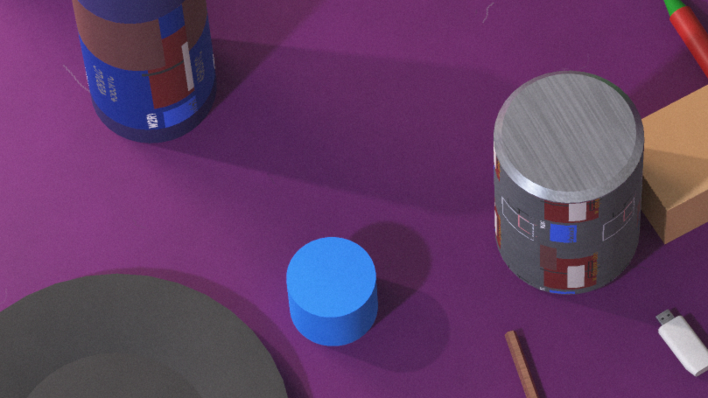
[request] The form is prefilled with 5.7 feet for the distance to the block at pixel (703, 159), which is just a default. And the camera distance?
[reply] 6.9 feet
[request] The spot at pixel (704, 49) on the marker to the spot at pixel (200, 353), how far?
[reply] 1 foot
